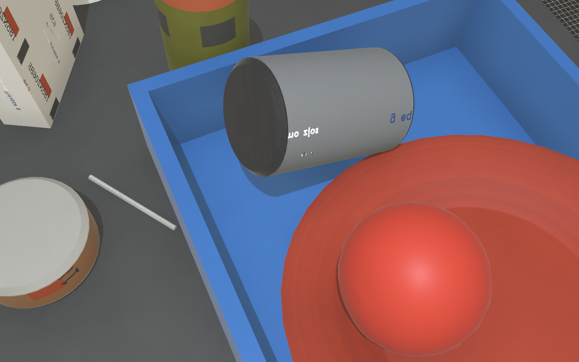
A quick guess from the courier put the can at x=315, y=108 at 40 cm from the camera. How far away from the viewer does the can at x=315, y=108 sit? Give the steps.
Physical span ≈ 7.0 cm
Edges: (314, 52), (323, 164)
Apparent span = √((323 - 314)² + (164 - 52)²) = 112 px
Focal length ≈ 540 px
Distance = focal length · physical span / apparent span = 540 · 7.0 / 112 = 33.8 cm
